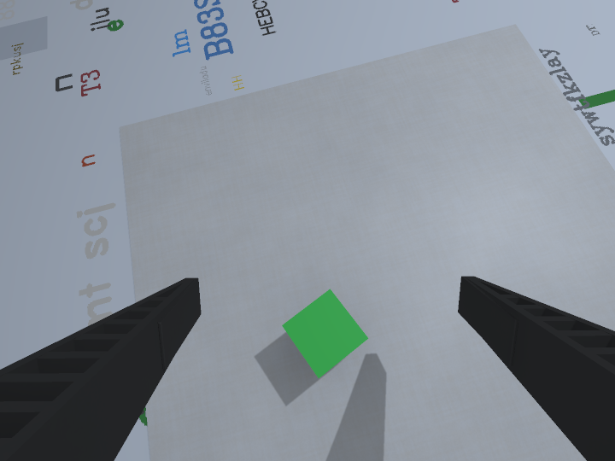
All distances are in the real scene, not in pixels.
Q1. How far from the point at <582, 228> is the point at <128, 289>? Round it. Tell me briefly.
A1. Straight line: 0.28 meters.

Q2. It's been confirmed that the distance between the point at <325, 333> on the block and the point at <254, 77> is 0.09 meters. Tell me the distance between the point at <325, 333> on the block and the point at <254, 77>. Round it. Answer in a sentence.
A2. It comes to 0.09 meters.

